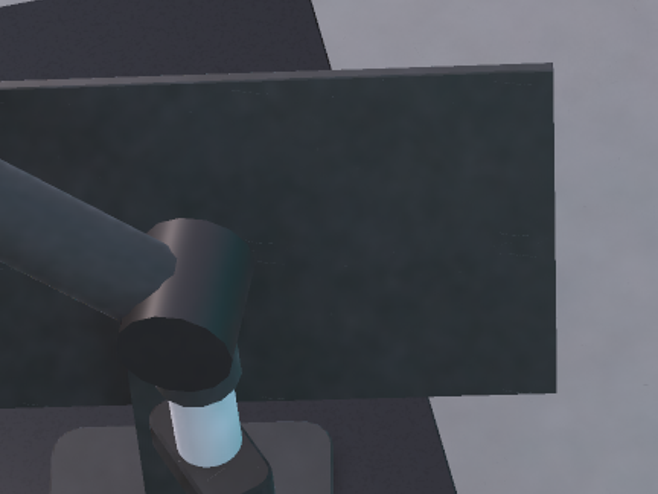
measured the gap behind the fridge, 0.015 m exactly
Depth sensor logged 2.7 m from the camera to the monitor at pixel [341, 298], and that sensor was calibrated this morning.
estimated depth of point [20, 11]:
3.27 m
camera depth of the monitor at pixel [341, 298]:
2.7 m
